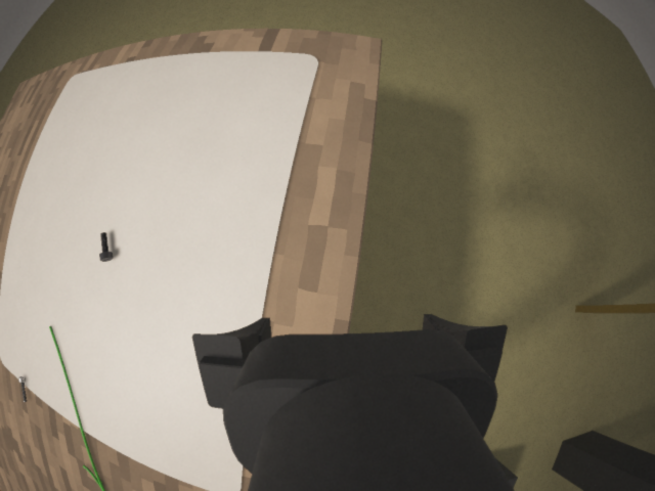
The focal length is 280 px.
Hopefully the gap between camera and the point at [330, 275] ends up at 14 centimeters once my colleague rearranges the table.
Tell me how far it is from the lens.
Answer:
It's roughly 24 centimeters from the lens.
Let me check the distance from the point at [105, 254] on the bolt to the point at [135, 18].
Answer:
It comes to 238 centimeters.
